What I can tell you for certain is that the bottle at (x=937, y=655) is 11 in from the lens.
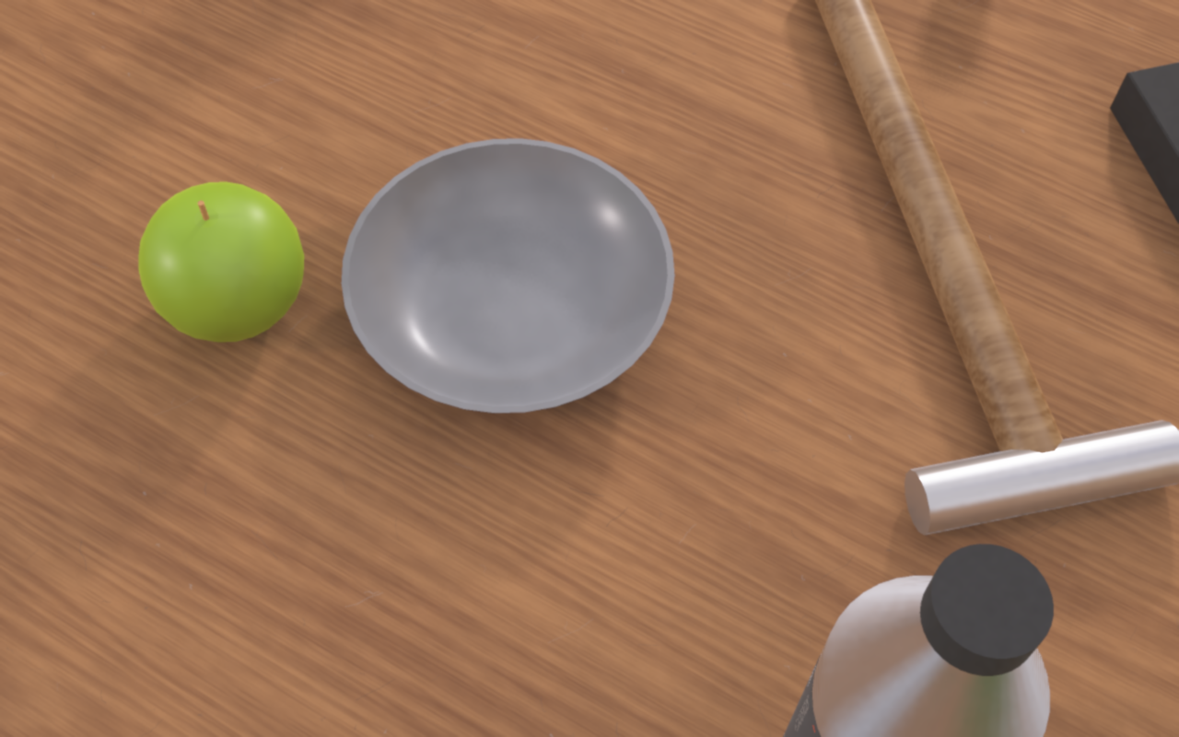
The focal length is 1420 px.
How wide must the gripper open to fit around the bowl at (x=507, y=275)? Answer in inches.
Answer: 4
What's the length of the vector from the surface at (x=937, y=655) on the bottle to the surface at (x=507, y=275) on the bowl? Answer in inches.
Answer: 10
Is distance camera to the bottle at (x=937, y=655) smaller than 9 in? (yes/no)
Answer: no
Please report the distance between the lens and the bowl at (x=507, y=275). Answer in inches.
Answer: 19
